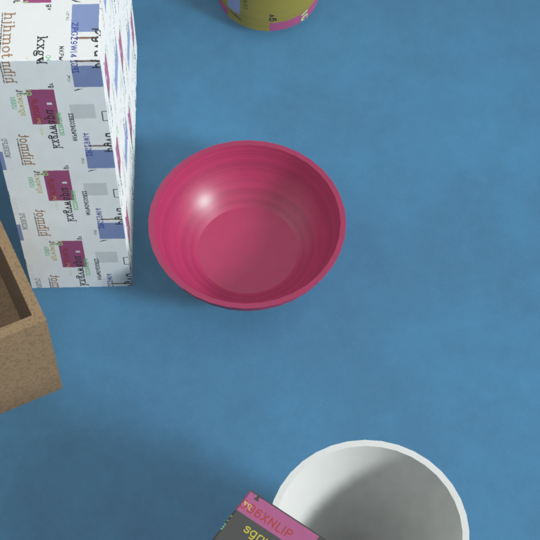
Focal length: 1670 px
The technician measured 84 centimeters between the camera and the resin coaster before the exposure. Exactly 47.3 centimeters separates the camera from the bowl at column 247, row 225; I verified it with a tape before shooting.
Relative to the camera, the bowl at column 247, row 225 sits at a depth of 47.3 centimeters.
